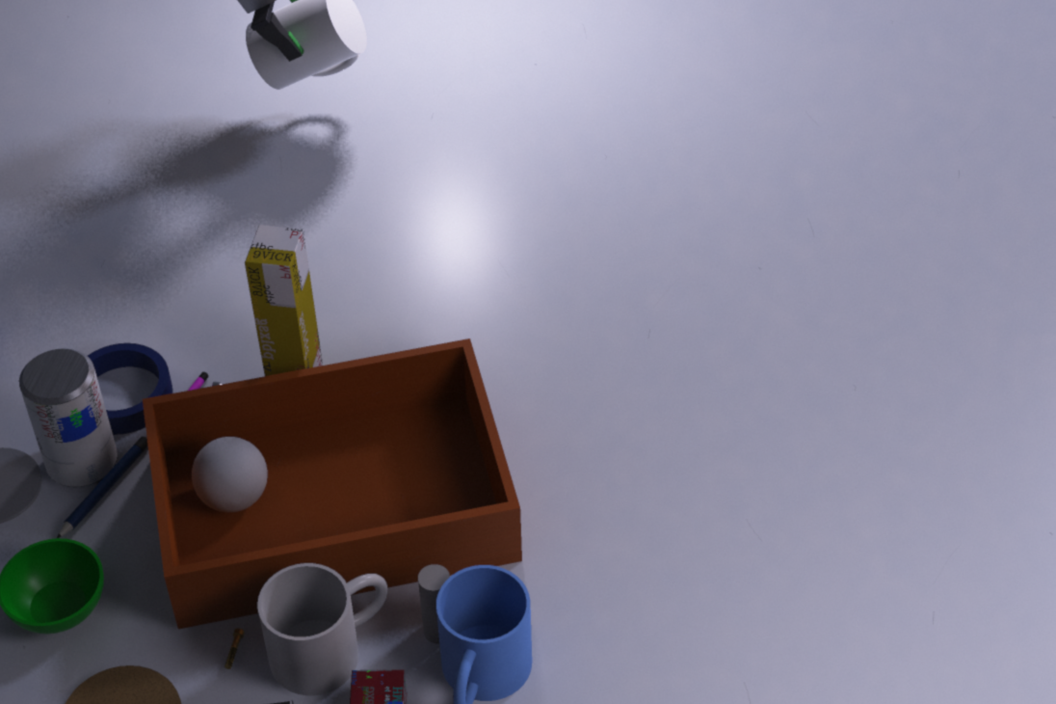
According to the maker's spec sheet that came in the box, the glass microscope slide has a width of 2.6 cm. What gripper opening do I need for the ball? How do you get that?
Depth ~ 163.7 cm
Edges: (203, 501), (256, 448)
Apparent size = sqrt((256 - 203)**2 + (501 - 448)**2) = 75 px
Focal length ~ 1870 px
True size = depth * apparent size / focal length = 163.7 * 75 / 1870 = 6.6 cm
